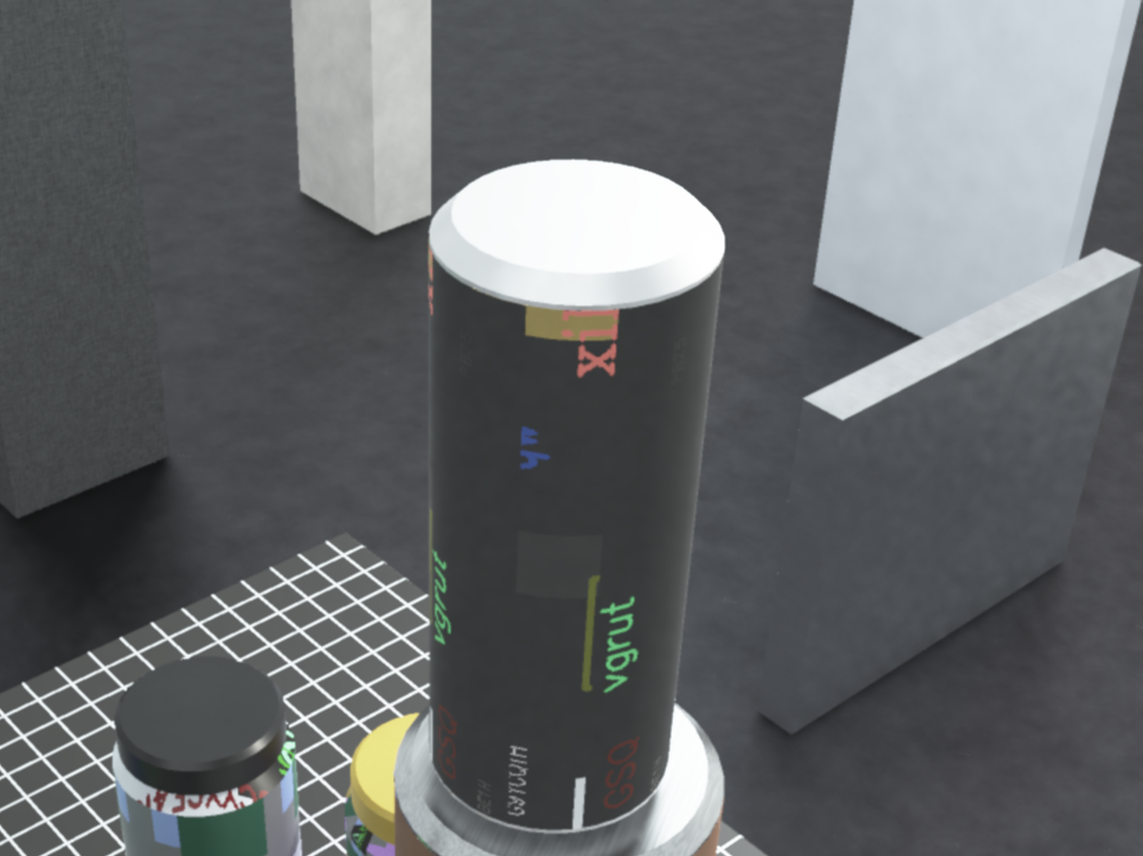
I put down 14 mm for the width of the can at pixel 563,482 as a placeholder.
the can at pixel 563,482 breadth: 51 mm
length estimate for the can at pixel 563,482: 138 mm
